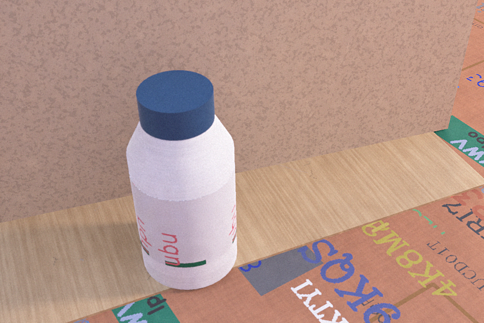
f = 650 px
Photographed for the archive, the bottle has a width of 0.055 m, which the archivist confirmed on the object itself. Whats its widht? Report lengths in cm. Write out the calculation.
True span ≈ 5.5 cm (given)
There's nothing to calculate: the width is 5.5 cm.
